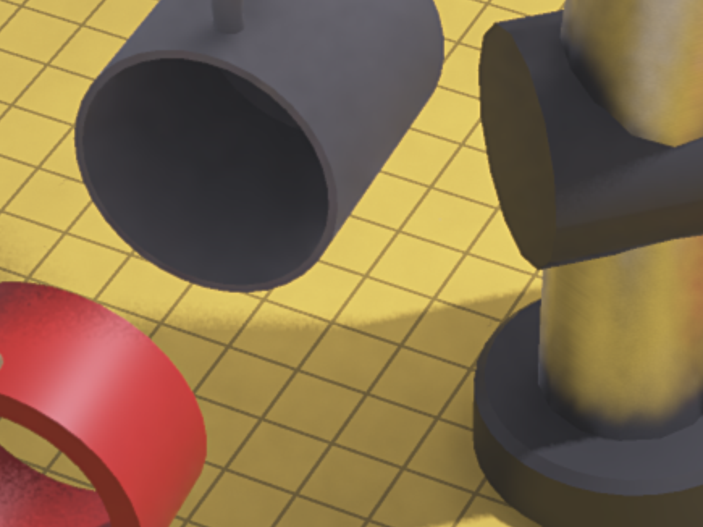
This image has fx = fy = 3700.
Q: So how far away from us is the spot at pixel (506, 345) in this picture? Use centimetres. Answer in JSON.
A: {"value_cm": 140.6}
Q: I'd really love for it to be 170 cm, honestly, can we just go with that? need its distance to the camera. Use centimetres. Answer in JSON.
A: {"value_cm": 140.6}
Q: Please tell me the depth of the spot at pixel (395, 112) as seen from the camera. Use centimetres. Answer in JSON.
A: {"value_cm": 118.8}
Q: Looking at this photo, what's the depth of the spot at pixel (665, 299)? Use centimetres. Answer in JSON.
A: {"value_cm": 132.2}
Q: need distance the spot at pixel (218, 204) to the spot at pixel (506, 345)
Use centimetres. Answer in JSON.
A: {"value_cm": 21.7}
